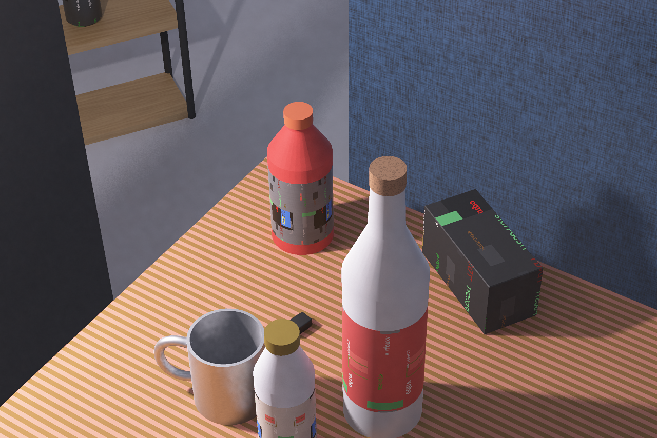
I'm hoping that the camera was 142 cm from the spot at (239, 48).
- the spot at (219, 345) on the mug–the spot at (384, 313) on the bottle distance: 22 cm
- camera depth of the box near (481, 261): 125 cm
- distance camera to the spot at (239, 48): 287 cm
